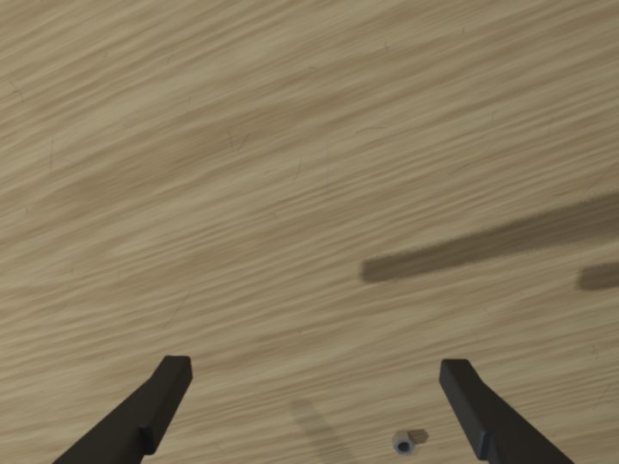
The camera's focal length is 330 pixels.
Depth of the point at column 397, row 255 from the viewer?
14.5 centimetres
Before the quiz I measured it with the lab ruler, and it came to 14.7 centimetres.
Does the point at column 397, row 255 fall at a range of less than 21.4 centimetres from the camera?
yep
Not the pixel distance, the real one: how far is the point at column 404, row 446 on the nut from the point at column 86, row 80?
22.6 centimetres
